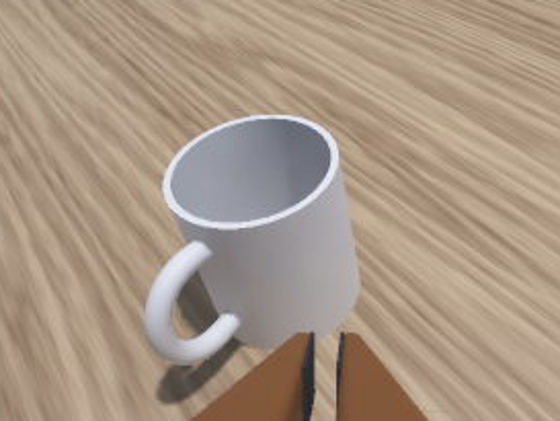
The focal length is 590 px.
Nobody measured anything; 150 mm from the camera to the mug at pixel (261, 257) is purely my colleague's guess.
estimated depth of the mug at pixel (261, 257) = 230 mm
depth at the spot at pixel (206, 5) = 571 mm
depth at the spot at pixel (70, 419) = 271 mm
